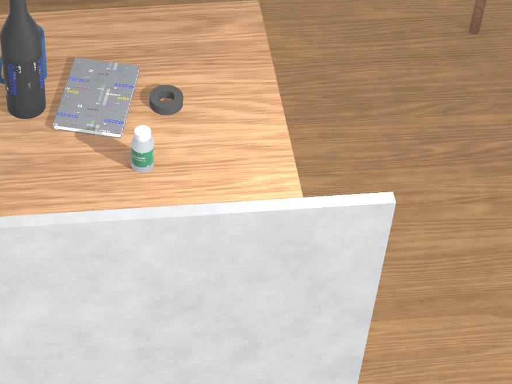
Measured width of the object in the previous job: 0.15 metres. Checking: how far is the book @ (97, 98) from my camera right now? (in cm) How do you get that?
Physical size ≈ 13.6 cm
Endpoints: (64, 88), (129, 106)
Size in pixels = √((129 - 64)² + (106 - 88)²) = 67 px
Focal length ≈ 1340 px
Distance = focal length · physical size / size in pixels = 1340 · 13.6 / 67 = 272.0 cm
